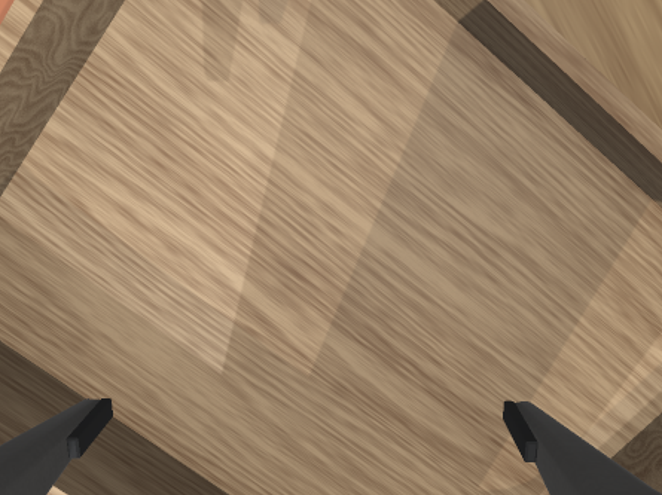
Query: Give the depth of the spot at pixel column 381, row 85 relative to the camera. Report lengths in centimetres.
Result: About 18.9 centimeters
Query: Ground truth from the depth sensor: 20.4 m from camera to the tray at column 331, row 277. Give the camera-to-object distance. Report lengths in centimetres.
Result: It looks closer to 20.4 centimeters, so I'd double-check that 20.4 m.
